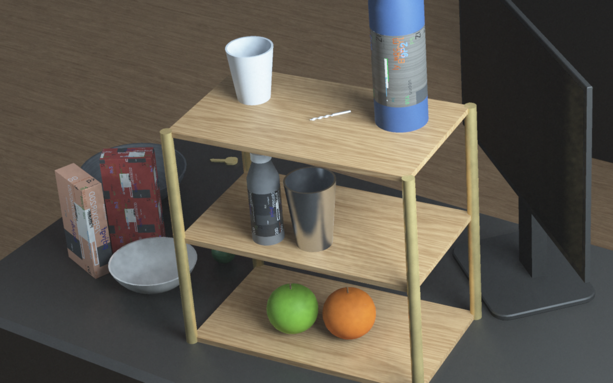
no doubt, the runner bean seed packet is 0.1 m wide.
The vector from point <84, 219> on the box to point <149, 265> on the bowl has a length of 0.14 m.
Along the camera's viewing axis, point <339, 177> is 3.15 m out.
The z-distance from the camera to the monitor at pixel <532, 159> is 2.67 m.
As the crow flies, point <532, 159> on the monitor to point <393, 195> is 0.46 m.
